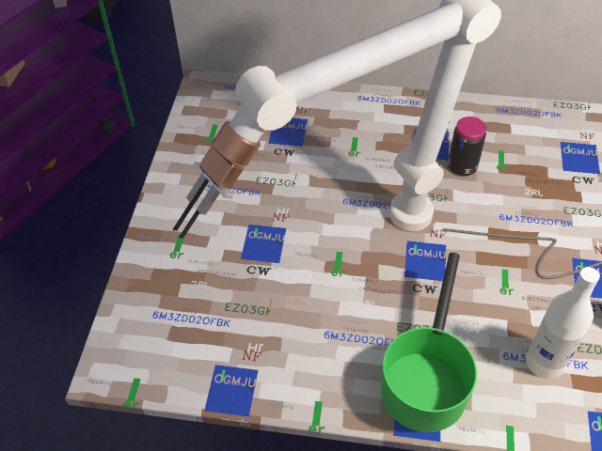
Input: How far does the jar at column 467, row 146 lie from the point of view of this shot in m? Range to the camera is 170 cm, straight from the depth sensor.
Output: 1.7
